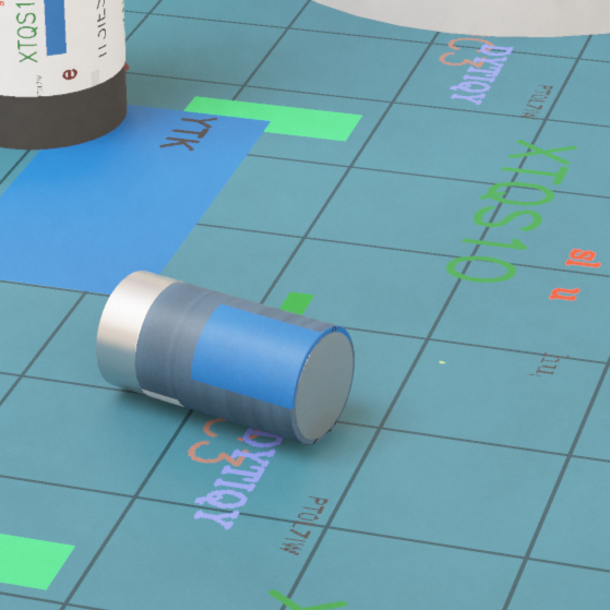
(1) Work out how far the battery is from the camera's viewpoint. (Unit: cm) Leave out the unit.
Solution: 62
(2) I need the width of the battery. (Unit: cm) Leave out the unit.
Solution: 2.5
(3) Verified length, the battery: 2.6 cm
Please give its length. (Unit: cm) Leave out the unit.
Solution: 2.6
